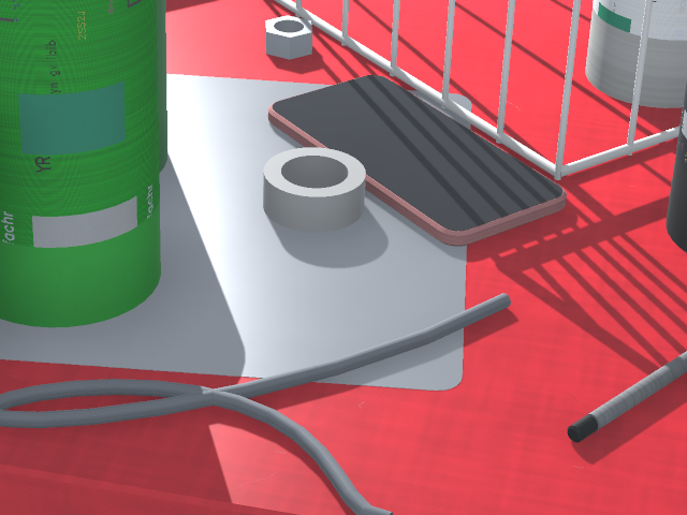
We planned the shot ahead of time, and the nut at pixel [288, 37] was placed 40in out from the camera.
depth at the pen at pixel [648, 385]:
29.9in.
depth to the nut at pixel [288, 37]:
40in.
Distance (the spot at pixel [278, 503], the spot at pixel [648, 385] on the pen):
6.6in.
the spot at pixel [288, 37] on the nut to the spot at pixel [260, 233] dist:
7.4in.
